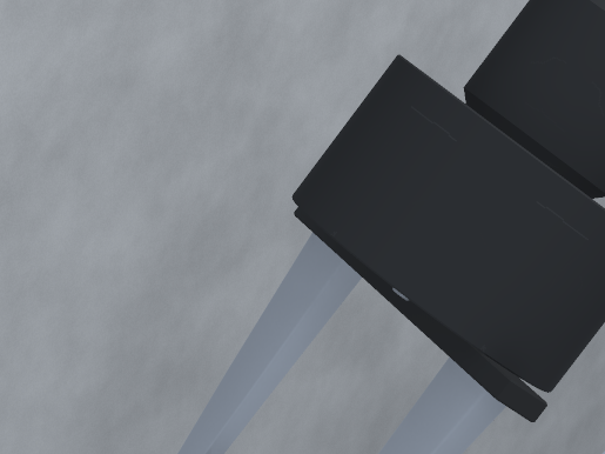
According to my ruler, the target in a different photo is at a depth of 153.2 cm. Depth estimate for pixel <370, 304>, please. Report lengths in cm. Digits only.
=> 136.6
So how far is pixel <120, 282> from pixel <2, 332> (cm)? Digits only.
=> 7.6
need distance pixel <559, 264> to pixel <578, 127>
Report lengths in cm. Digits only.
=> 3.5
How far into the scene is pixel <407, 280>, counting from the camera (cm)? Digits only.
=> 63.4
